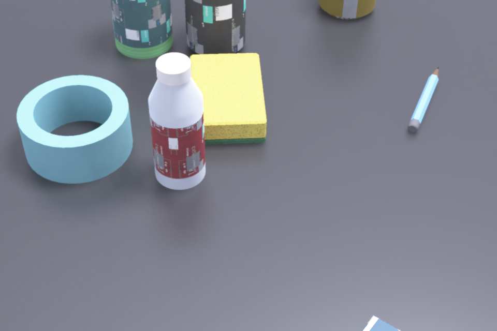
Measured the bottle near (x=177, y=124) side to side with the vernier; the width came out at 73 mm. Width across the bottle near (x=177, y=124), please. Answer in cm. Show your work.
Actual span ≈ 7.3 cm (as stated)
No estimate is needed, so the answer is 7.3 cm.
